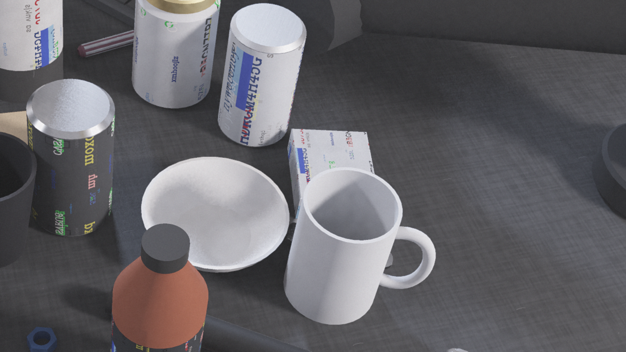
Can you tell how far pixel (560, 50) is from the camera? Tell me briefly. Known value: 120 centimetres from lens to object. The z-distance from the camera to pixel (560, 50) is 120 centimetres.
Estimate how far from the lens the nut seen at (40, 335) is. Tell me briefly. Measured from the camera, the nut seen at (40, 335) is 82.5 centimetres away.
